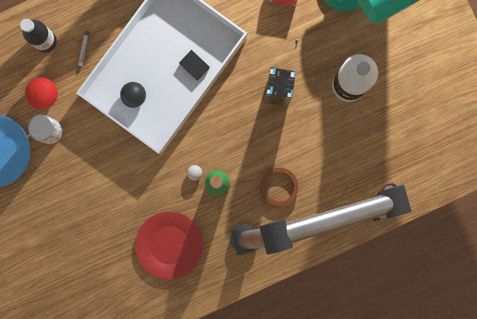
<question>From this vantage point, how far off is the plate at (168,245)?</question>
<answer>8.4 feet</answer>
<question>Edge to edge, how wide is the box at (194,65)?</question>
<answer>0.2 feet</answer>
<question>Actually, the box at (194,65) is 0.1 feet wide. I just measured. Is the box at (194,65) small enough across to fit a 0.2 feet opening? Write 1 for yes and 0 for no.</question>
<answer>1</answer>
